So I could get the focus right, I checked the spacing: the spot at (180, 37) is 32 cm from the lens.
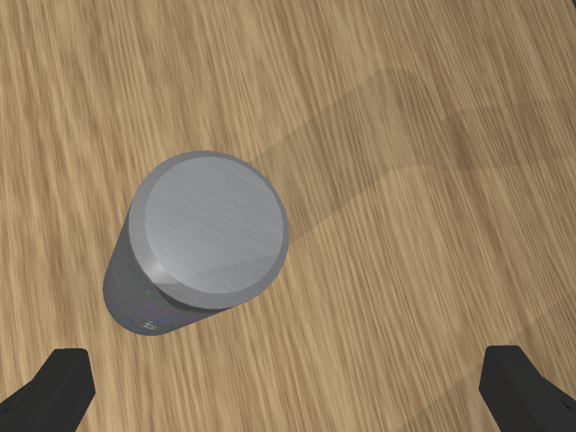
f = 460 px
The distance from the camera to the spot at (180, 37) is 32 cm.
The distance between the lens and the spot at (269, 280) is 15.2 cm.
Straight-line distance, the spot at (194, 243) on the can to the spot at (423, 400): 24.1 cm.
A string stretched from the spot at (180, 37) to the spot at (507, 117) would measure 31.1 cm.
